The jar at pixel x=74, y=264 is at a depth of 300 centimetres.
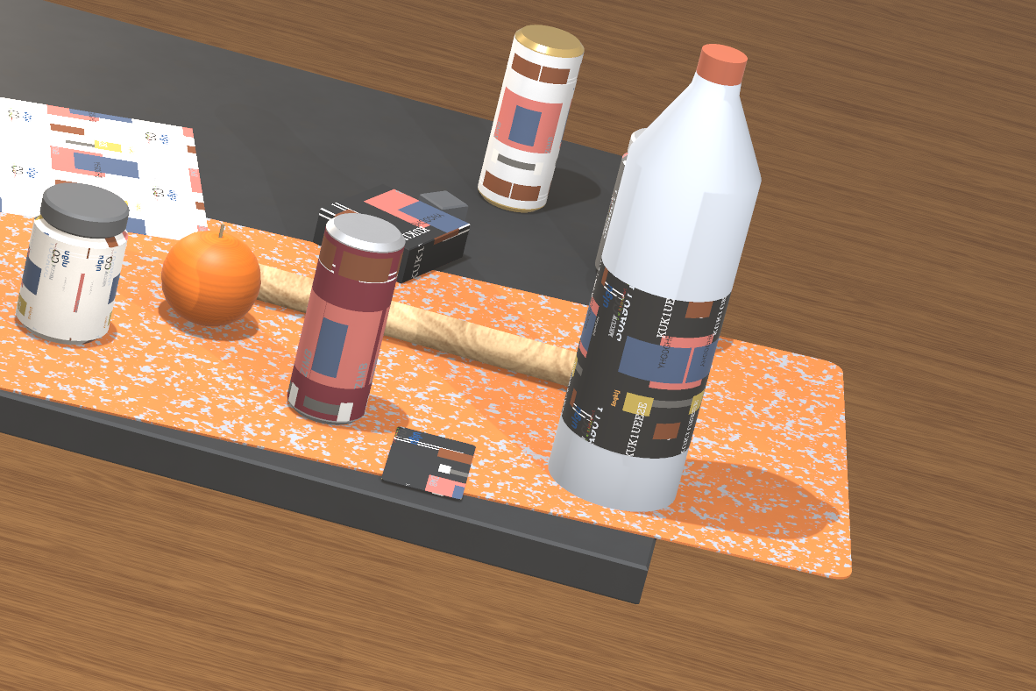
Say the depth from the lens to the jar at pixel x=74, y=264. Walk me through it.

Distance from the camera ≈ 300.0 cm (from the question)
There's nothing to calculate: the depth is 300.0 cm.
